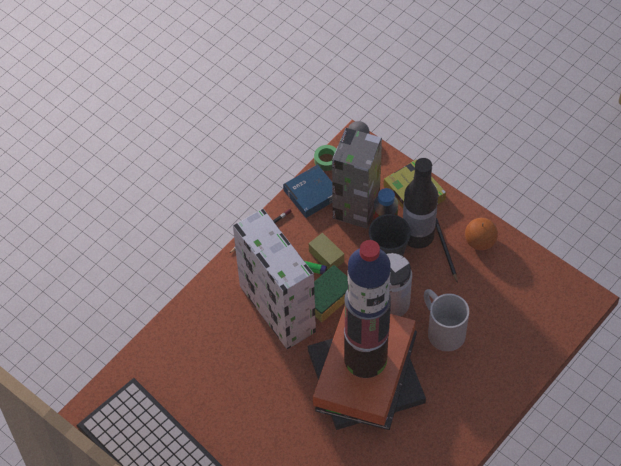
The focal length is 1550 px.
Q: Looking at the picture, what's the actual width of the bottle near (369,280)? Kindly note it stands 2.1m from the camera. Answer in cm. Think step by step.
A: Distance from the camera = 210.0 cm (from the question)
Edge pixels: (348, 279), (389, 279)
Apparent size = 389 - 348 = 41 px
True size = distance from the camera * apparent size / focal length = 210.0 * 41 / 1550 = 5.6 cm
